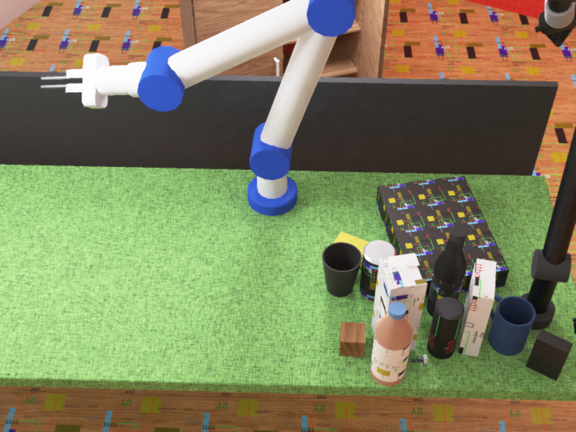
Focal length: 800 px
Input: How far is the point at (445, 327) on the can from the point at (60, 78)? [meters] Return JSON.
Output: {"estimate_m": 0.91}
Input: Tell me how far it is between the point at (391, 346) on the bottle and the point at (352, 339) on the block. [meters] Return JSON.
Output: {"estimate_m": 0.12}
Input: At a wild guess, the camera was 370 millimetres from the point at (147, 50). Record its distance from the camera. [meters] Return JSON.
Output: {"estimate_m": 3.62}
